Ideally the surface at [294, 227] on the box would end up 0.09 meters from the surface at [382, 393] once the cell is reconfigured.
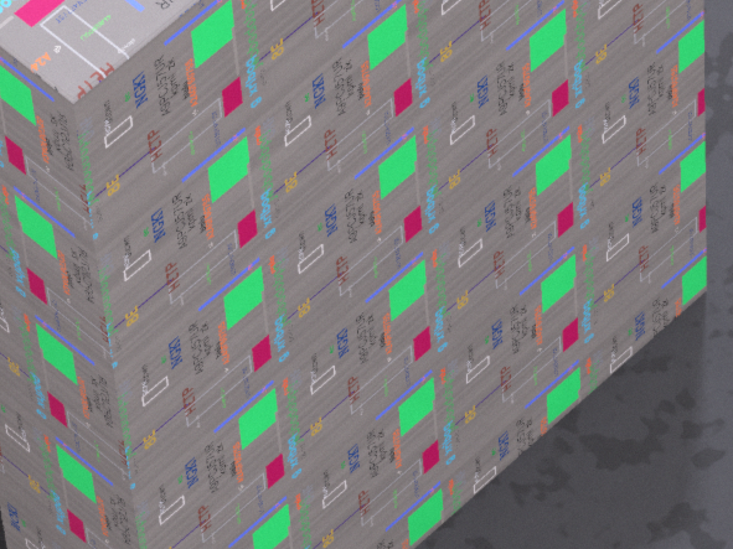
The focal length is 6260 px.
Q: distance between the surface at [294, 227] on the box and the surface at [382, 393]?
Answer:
That's roughly 0.1 meters.
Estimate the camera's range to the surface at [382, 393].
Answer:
1.58 meters, roughly.
